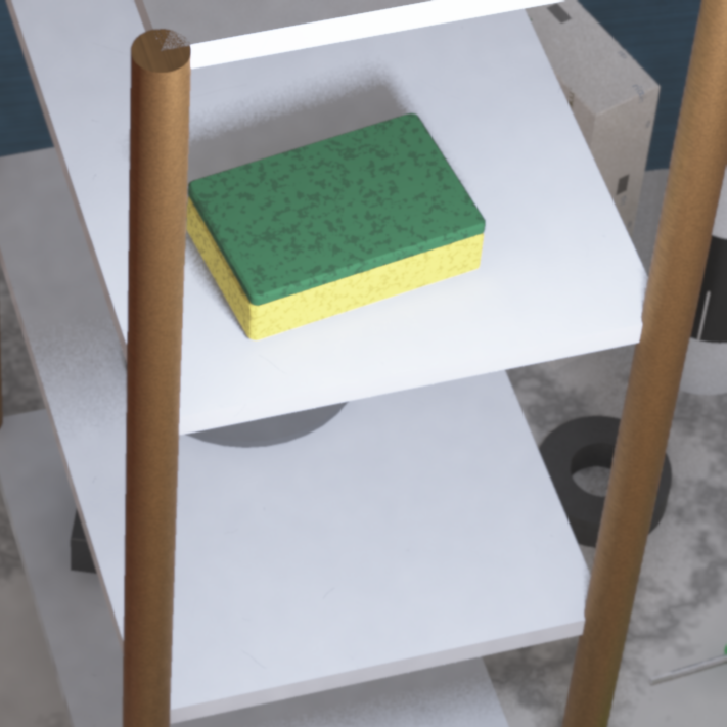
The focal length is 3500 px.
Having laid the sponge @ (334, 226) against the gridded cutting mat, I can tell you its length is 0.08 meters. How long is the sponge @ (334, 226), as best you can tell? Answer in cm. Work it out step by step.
True size = 8.0 cm (given)
There's nothing to calculate: the length is 8.0 cm.
